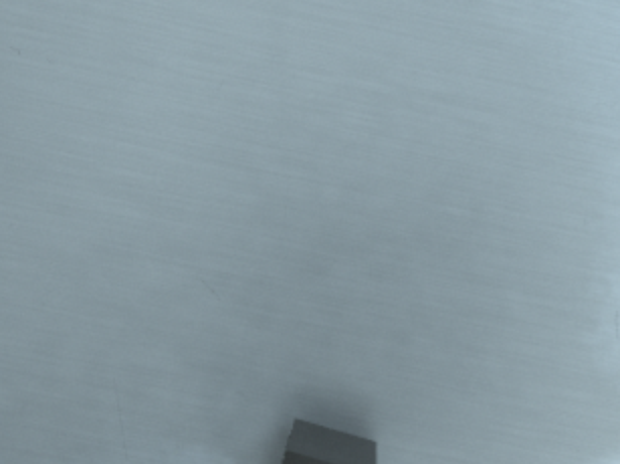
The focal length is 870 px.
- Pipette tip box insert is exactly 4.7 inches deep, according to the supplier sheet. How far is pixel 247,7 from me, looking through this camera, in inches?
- About 8.3 inches
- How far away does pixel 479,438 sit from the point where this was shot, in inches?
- About 8.7 inches
